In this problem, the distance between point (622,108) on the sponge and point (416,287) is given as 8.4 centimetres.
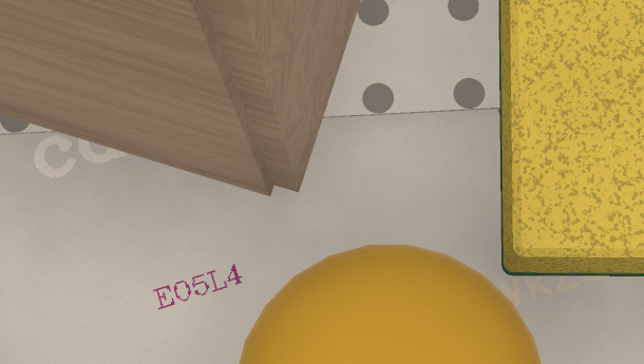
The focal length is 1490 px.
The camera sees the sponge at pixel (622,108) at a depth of 42 centimetres.
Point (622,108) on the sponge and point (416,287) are 8.4 centimetres apart.
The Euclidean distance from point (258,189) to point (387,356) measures 9.8 centimetres.
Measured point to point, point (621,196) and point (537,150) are 2.7 centimetres apart.
